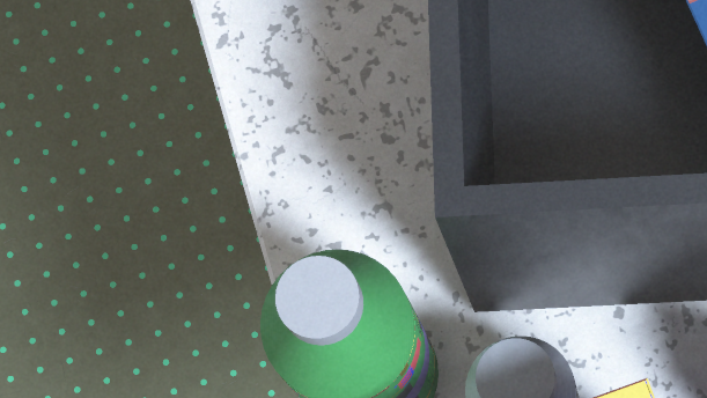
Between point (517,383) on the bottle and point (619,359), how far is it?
102mm
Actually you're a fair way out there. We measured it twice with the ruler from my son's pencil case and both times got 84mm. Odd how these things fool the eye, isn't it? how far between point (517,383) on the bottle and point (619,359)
84mm
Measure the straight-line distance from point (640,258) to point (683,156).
86mm
